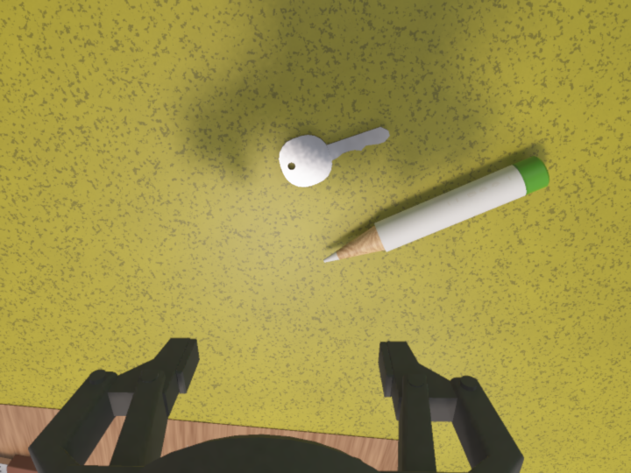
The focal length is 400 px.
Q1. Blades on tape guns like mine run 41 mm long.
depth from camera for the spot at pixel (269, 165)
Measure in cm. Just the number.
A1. 19.3

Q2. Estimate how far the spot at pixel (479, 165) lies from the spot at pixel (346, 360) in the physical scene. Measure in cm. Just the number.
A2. 13.7

